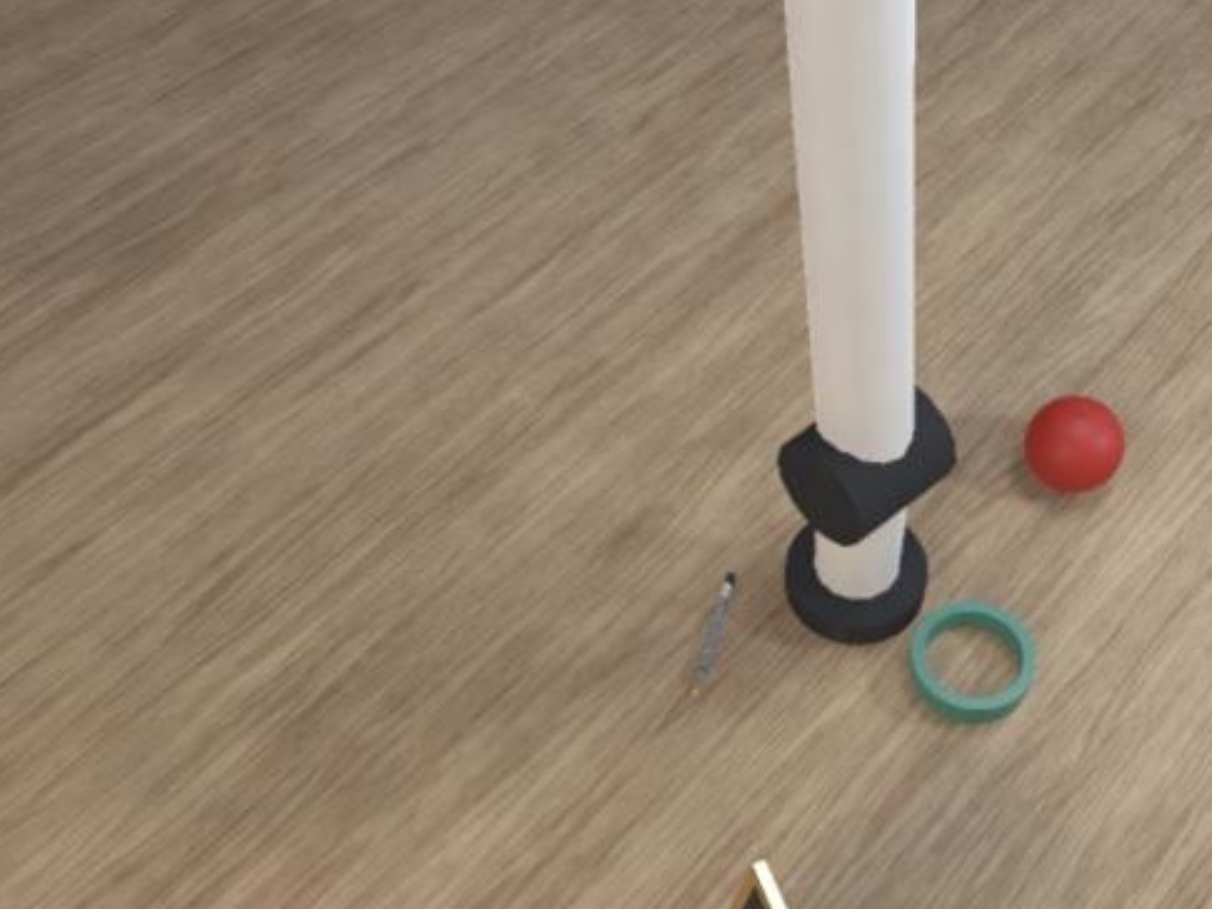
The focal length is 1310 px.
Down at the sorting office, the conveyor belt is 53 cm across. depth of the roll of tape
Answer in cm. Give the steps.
Actual size ≈ 9.4 cm
Edges: (910, 663), (1035, 663)
Size in pixels = 1035 - 910 = 125 px
Distance = focal length · actual size / size in pixels = 1310 · 9.4 / 125 = 98.5 cm
